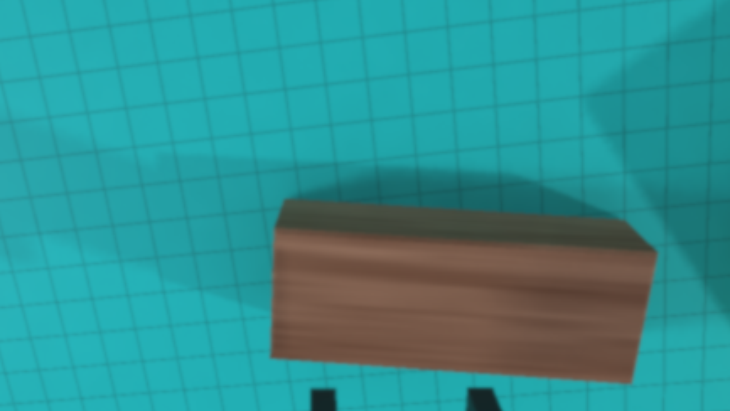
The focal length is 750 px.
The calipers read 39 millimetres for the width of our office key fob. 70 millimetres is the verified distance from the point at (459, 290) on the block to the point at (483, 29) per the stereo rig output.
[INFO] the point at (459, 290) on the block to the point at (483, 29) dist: 70 millimetres.
